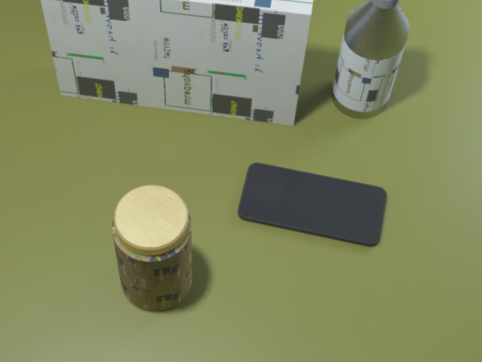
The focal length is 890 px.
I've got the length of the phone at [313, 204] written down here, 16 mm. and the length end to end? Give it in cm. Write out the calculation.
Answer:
16 mm can't be right, so I'll go by the picture.
Distance ≈ 101.8 cm
Opposite edges: (243, 190), (382, 218)
Apparent span = √((382 − 243)² + (218 − 190)²) = 142 px
Actual span = distance × apparent span ÷ focal length = 101.8 × 142 ÷ 890 = 16.2 cm
